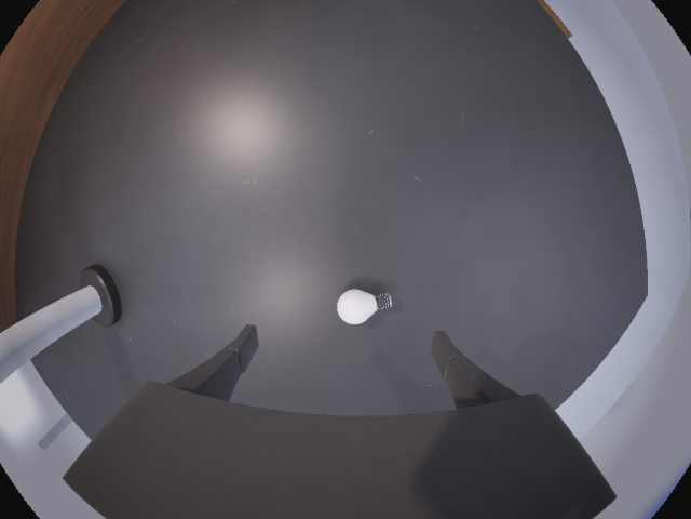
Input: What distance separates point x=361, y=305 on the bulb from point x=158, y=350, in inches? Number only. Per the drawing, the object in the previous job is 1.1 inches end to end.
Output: 11.1
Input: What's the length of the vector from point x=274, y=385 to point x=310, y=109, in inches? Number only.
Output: 11.5
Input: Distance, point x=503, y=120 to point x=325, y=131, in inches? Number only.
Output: 7.1
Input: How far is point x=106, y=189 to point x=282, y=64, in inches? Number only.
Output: 10.2
